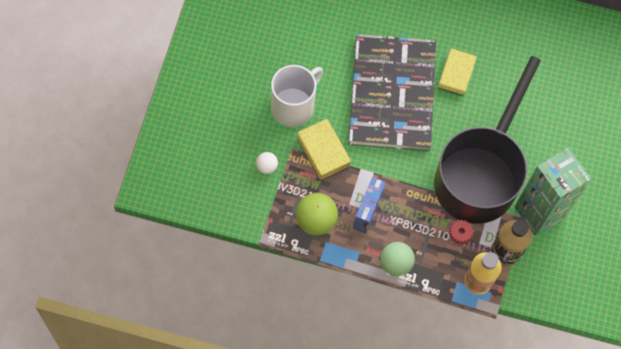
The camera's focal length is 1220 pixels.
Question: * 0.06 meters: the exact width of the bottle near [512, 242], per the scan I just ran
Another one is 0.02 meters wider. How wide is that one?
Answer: 0.08 meters

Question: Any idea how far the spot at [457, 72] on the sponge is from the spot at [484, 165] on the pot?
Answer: ~0.21 meters

